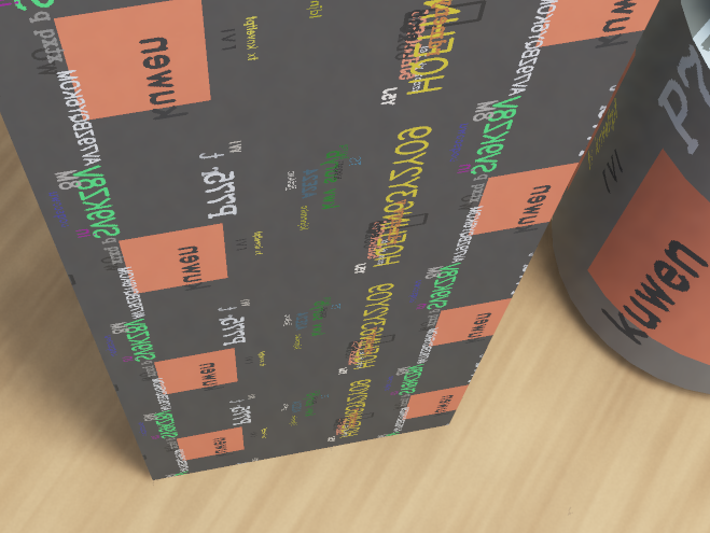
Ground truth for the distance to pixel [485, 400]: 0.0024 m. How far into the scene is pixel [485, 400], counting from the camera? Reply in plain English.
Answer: I think there's been a mix-up: it looks like 0.306 m, not 0.0024 m.
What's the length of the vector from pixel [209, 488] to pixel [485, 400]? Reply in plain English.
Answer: Somewhere around 0.073 m.
